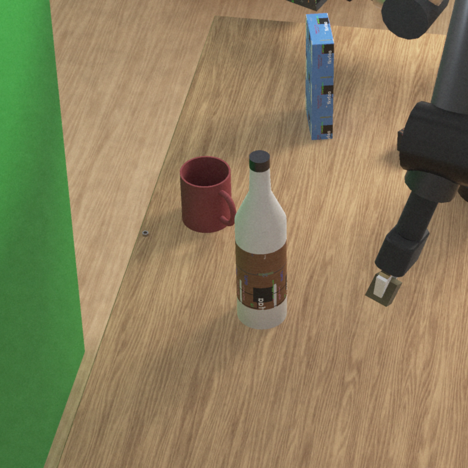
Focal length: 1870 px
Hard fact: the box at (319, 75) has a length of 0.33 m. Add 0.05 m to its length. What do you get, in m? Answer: 0.38
